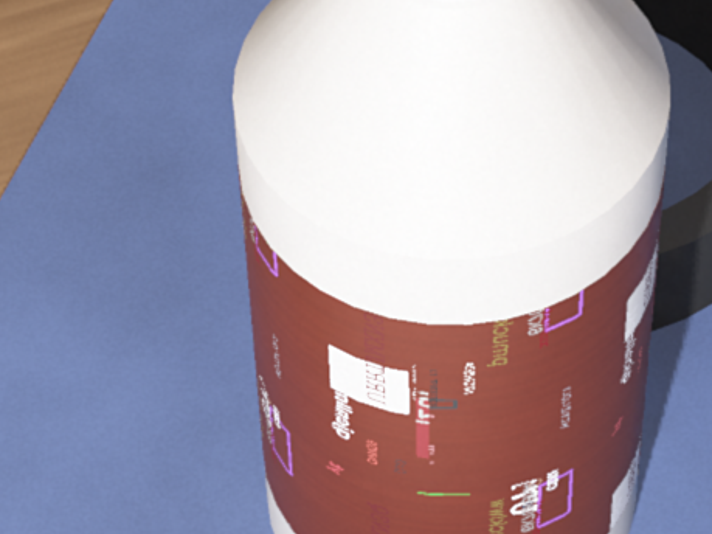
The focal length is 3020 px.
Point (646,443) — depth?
Point (646,443) sits about 0.555 m away.
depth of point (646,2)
0.611 m, roughly.
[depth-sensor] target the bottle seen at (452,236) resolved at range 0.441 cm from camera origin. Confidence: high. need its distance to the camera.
I think there's been a mix-up: it looks like 0.441 m, not 0.441 cm.
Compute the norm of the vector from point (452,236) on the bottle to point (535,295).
Roughly 0.02 m.
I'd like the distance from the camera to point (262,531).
Close to 0.546 m.
